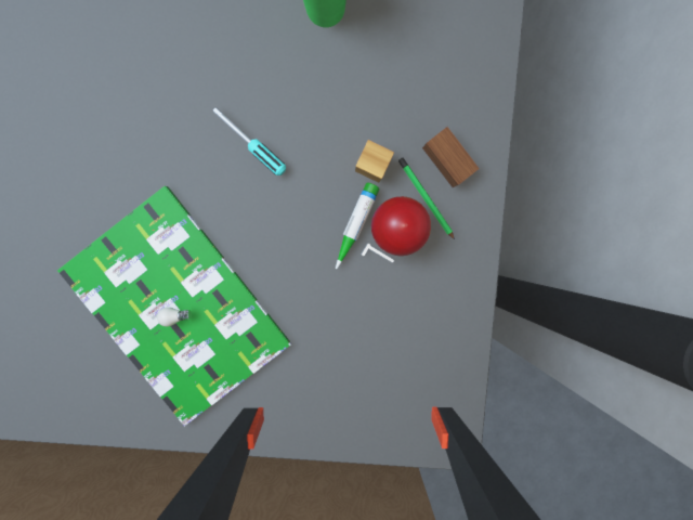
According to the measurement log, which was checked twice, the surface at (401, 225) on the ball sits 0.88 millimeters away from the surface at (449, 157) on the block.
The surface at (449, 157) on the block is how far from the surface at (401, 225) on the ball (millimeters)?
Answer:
It looks closer to 110 millimeters, so I'd double-check that 0.88 millimeters.
